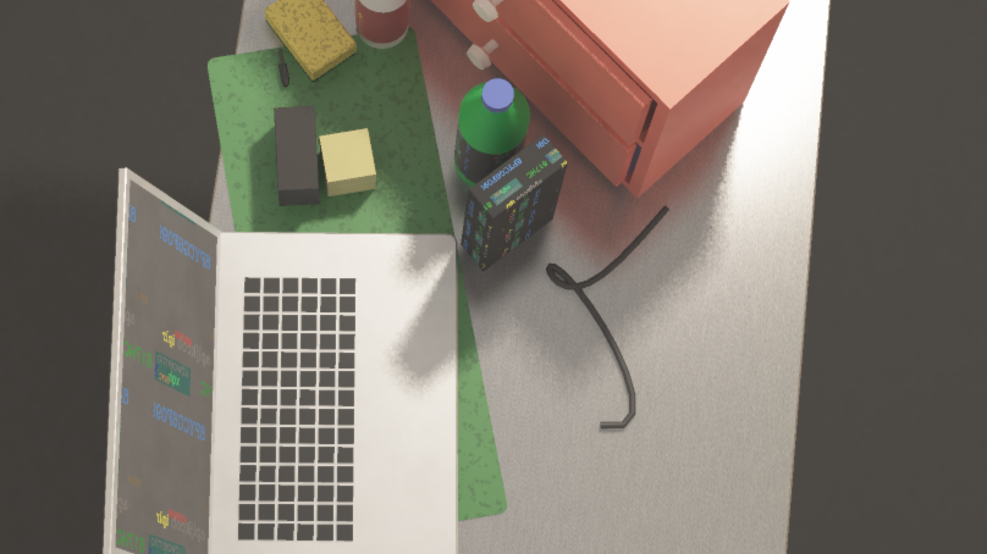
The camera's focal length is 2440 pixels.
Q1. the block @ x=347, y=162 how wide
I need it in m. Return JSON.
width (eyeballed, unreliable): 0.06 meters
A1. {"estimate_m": 0.05}

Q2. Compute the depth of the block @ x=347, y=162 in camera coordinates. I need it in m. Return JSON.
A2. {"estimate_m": 2.43}

